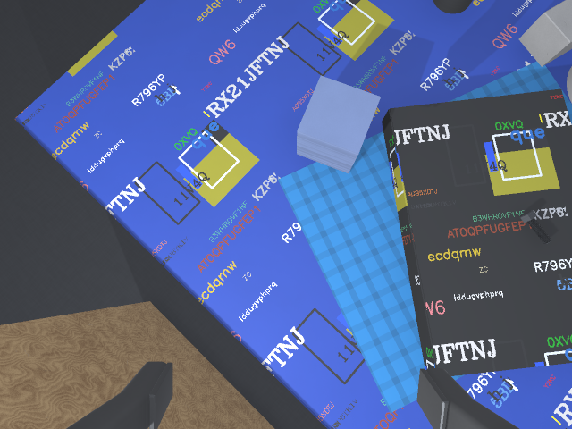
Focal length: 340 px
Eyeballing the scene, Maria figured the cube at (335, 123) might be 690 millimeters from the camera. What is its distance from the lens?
approx. 252 millimeters

